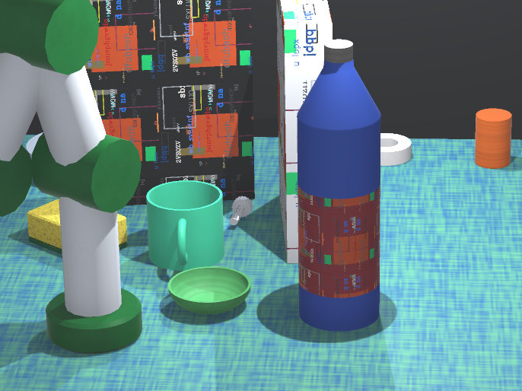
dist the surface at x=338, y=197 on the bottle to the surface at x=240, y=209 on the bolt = 0.34 meters.
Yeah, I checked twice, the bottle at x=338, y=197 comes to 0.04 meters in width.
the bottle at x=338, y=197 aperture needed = 0.04 meters.
